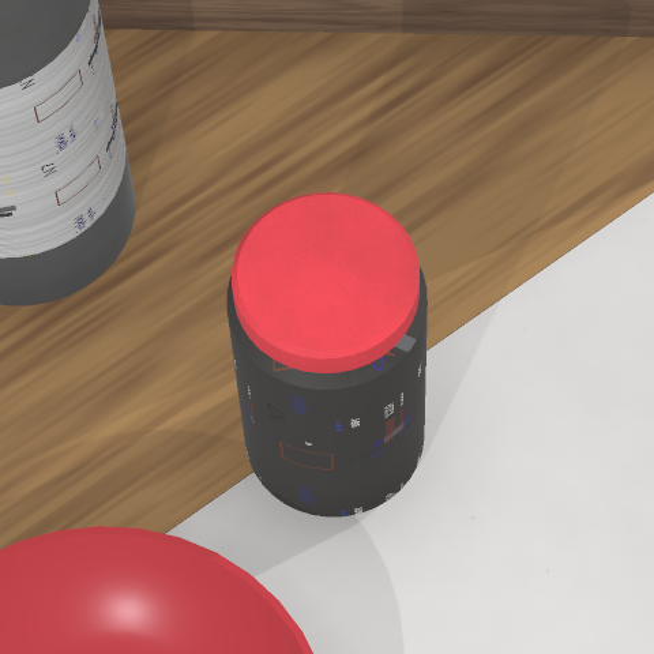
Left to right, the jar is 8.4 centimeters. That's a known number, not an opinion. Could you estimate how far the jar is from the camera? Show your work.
Actual size = 8.4 cm (your figure)
Endpoints: (233, 354), (425, 354)
Size in the image = 425 - 233 = 192 px
Focal length: about 2460 px
Distance = focal length * actual size / size in the image = 2460 * 8.4 / 192 = 107.6 cm
